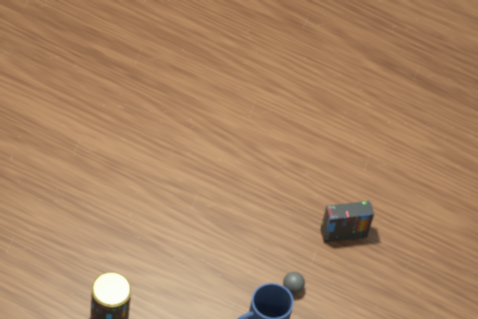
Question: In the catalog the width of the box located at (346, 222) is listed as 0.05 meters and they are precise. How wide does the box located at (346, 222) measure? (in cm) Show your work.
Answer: Physical size = 5.0 cm (given)
No estimate is needed, so the answer is 5.0 cm.
